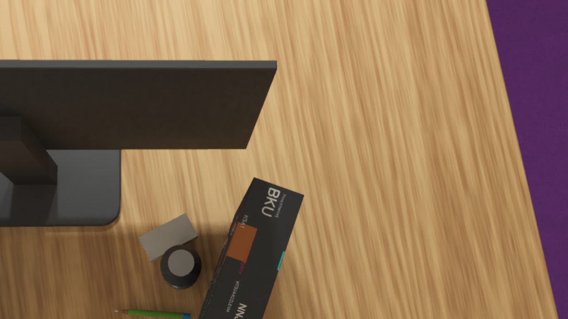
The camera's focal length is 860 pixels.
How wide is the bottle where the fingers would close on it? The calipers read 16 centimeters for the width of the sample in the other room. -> 5 centimeters
